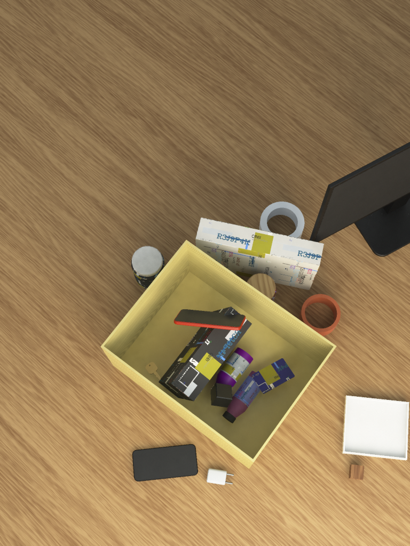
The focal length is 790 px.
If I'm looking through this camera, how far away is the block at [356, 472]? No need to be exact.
Roughly 6 ft from the viewpoint.
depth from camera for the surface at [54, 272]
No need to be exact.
6 ft from the camera.
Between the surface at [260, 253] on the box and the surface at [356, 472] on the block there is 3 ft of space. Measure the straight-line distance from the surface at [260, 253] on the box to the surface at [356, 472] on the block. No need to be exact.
It comes to 3 ft.
